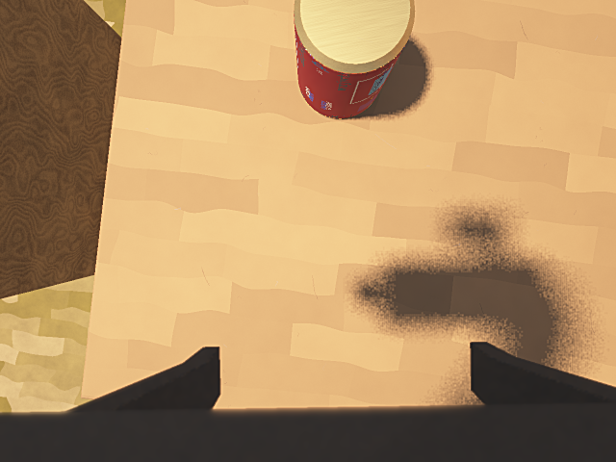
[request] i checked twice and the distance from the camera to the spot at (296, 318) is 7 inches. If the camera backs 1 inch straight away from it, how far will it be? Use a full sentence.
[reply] That would be 8 inches.
